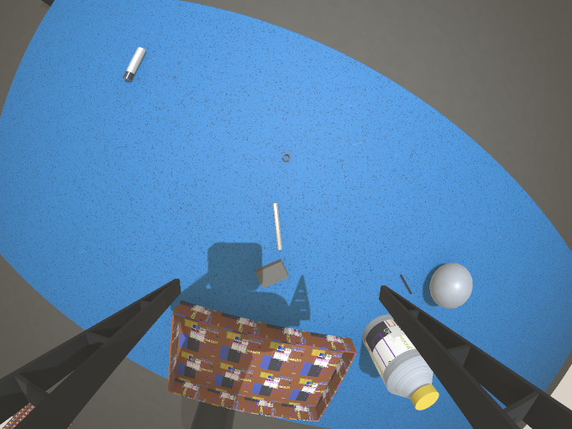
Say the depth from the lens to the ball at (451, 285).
0.28m
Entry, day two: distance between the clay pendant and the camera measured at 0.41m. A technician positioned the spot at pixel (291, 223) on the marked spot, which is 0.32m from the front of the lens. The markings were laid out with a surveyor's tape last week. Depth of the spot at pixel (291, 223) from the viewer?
0.32m
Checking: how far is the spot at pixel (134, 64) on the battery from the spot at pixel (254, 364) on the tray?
0.478m
